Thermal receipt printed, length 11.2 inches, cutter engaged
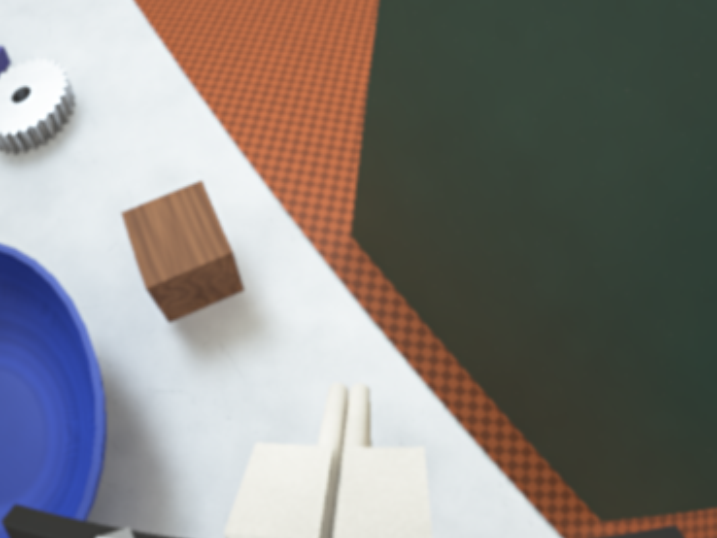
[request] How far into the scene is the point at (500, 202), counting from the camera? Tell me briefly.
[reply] It's about 25.5 inches away.
